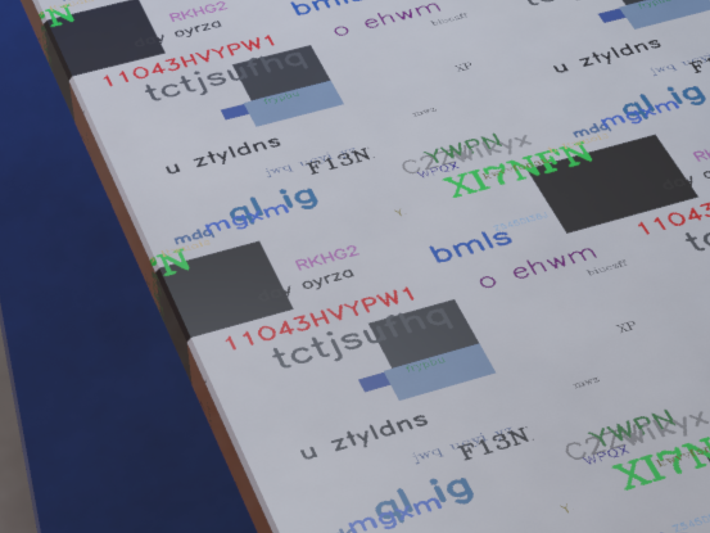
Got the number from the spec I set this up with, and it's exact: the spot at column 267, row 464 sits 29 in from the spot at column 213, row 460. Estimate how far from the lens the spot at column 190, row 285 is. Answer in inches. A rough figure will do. Approx. 41 in.
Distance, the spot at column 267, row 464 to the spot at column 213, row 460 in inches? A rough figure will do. 29 in.
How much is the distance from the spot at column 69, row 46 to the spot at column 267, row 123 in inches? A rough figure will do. Approx. 4 in.
